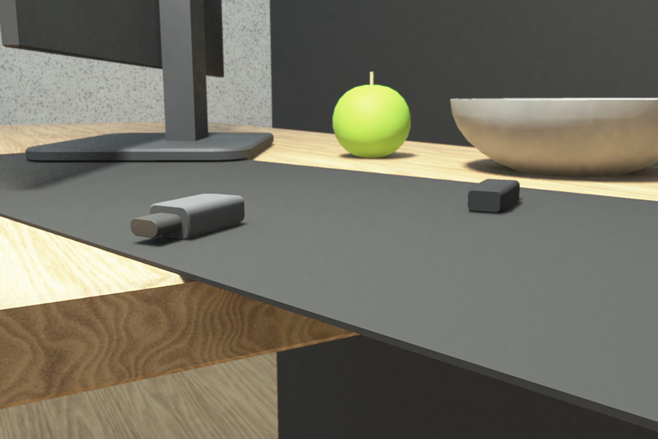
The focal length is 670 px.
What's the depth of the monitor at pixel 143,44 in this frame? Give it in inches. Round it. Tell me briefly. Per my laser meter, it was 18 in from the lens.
Based on your figure, 18 in.
